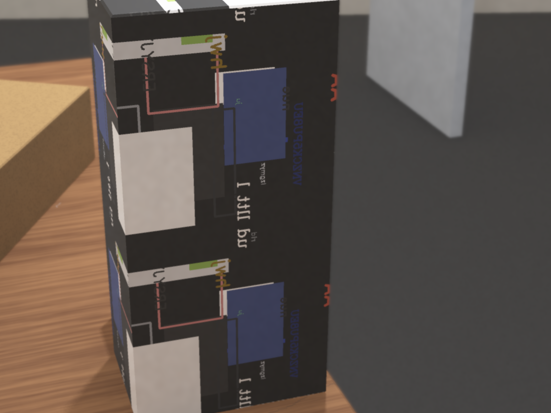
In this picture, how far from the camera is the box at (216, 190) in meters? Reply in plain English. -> The box at (216, 190) has a depth from the camera of 0.39 m.
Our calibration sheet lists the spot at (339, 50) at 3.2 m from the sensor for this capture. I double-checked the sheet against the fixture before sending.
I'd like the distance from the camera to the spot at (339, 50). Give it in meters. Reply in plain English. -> Along the camera's viewing axis, the spot at (339, 50) is 3.2 m out.
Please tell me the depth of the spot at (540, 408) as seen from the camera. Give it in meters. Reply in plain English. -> Relative to the camera, the spot at (540, 408) sits at a depth of 1.581 m.
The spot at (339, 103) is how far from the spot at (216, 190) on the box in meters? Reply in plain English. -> The 3D distance between the spot at (216, 190) on the box and the spot at (339, 103) comes to 2.391 m.
